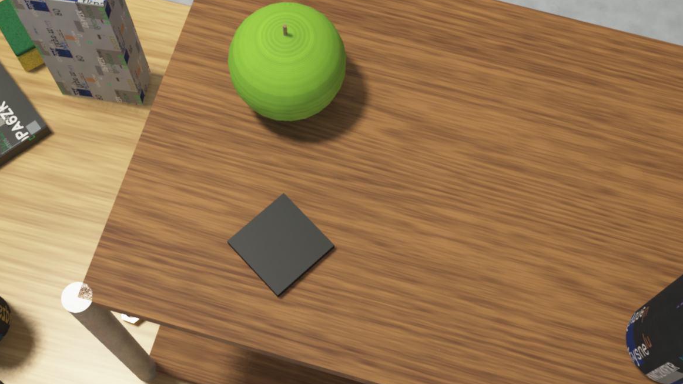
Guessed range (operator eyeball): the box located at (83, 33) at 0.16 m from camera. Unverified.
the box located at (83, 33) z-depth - 0.81 m
